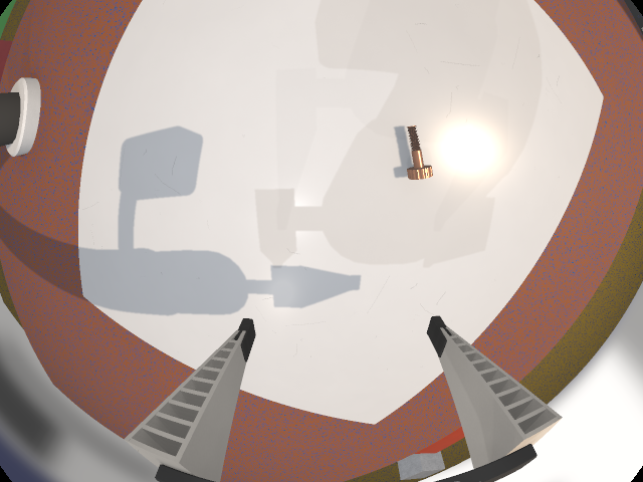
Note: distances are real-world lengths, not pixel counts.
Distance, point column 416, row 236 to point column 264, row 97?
123 mm
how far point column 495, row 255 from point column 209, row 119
215 mm
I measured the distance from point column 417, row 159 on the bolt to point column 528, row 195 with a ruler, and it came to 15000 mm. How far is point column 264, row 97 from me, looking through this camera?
117 mm
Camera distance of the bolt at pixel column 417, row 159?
120 mm
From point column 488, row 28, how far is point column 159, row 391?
500 mm
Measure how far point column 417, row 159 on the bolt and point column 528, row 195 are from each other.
I think there's been a mix-up: it looks like 104 mm, not 15000 mm.
